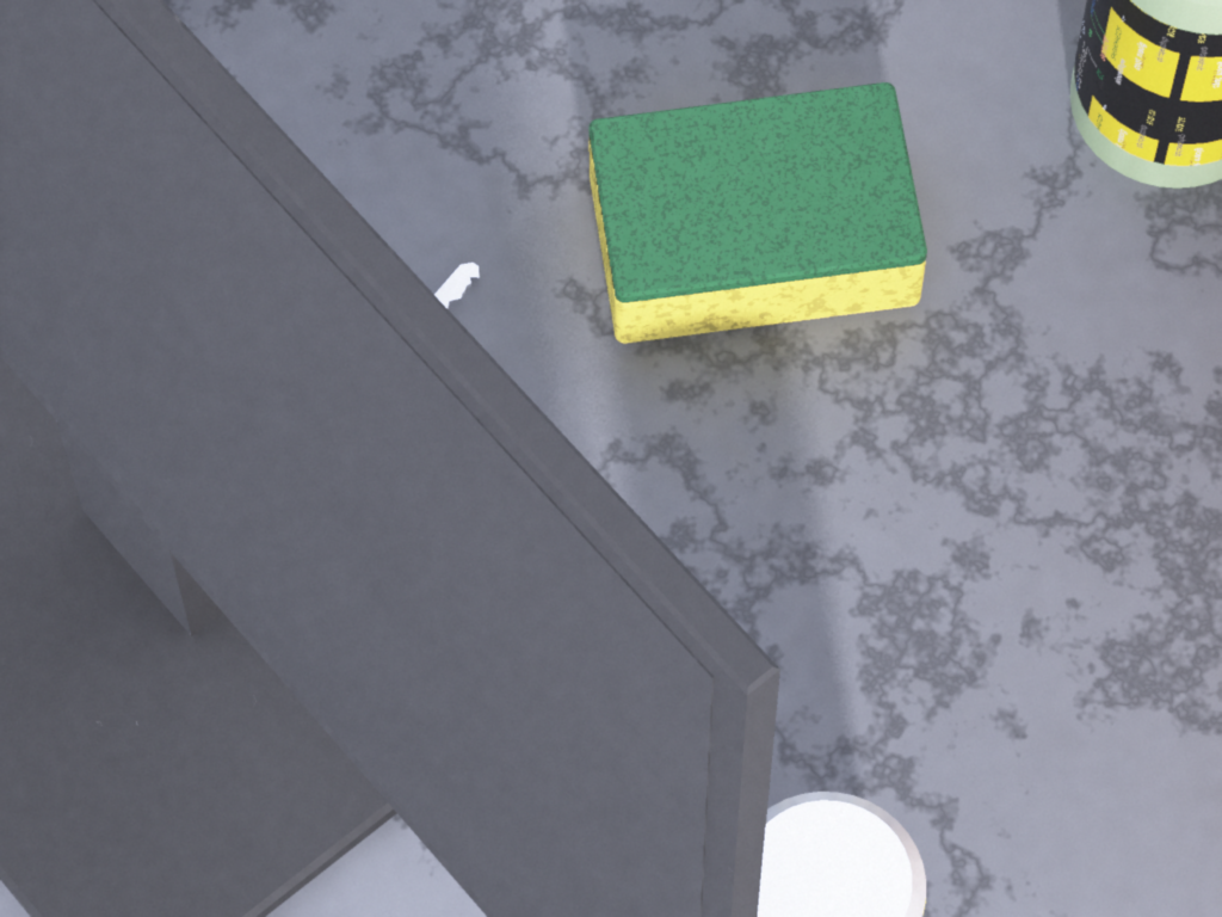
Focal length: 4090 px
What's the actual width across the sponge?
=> 0.07 m
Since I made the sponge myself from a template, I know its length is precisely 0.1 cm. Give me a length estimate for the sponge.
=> Roughly 0.1 m. The 0.1 cm figure must have the wrong number or unit.
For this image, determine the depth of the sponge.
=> 1.28 m
